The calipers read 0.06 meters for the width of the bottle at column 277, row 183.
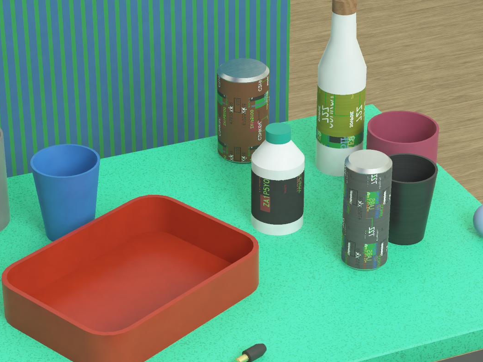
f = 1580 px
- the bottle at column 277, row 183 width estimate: 0.06 meters
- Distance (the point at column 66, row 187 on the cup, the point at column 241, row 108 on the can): 0.28 meters
